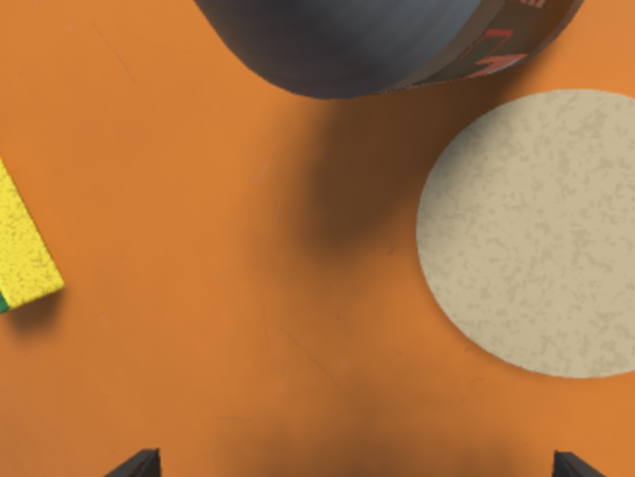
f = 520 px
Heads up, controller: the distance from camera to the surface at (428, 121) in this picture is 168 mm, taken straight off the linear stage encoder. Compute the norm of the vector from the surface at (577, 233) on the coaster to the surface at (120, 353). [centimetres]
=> 26.6 cm
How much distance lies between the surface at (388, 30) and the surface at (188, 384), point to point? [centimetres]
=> 25.6 cm
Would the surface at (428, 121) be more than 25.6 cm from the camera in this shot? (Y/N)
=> N
